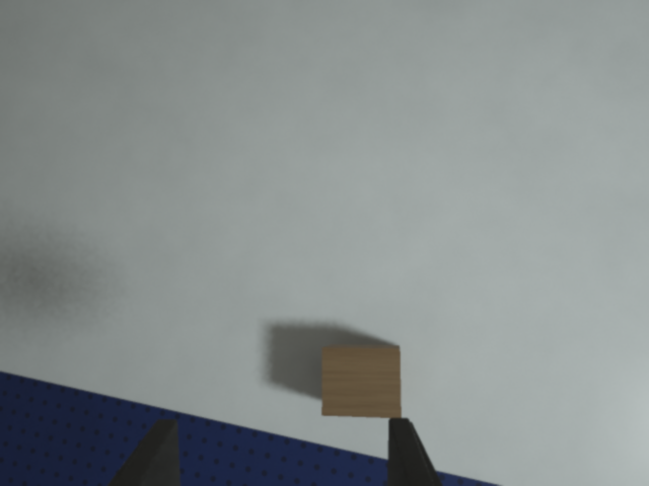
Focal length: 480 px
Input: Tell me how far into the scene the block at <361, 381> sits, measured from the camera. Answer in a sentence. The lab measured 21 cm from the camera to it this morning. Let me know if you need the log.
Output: The depth is 21 cm.
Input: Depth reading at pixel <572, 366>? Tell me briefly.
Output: Depth: 22.8 cm.
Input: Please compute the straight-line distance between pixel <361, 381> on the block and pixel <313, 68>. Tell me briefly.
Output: 17.4 cm
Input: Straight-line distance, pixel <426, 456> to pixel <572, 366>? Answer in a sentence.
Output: I get 16.7 cm.
